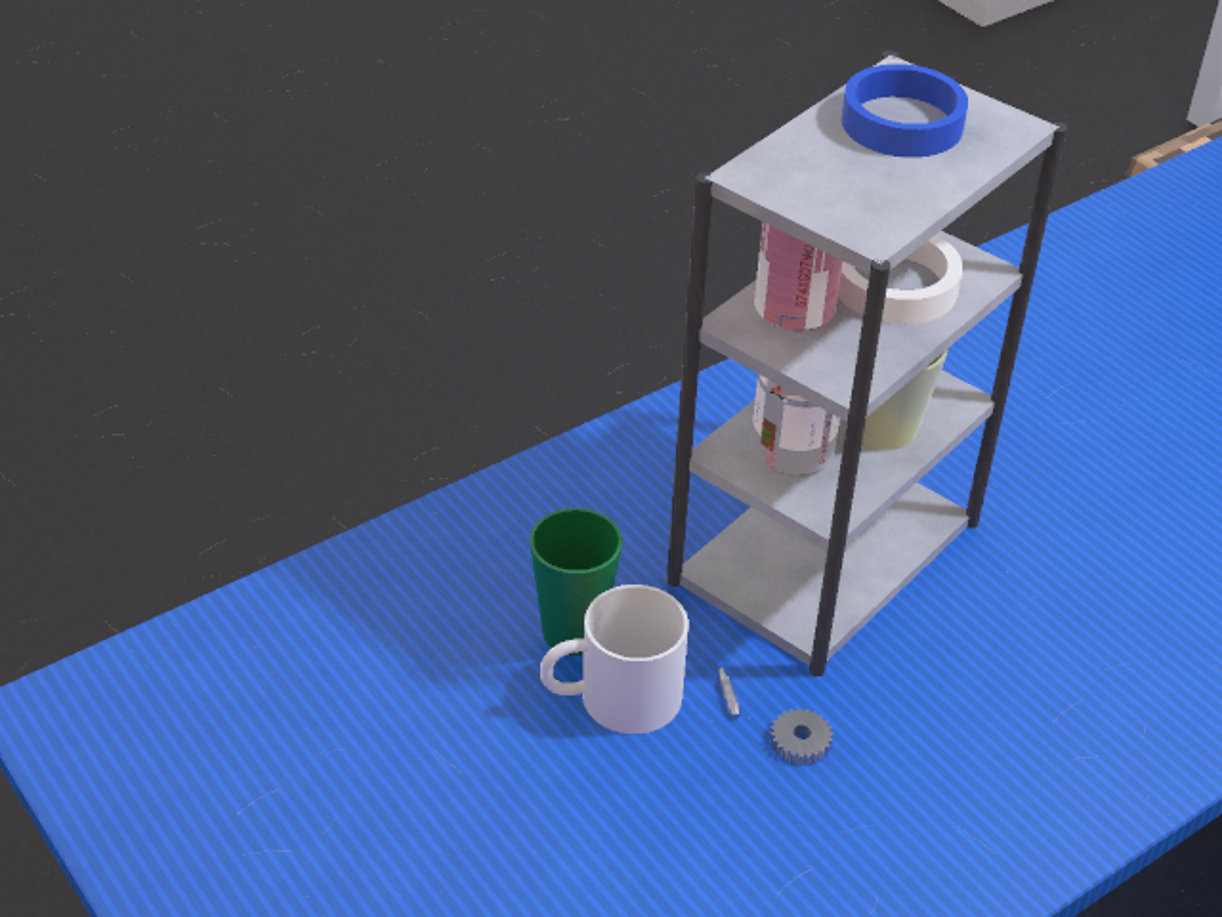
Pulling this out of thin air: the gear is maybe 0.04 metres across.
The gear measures 0.05 metres across.
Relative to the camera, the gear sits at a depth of 1.5 metres.
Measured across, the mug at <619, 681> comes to 0.09 metres.
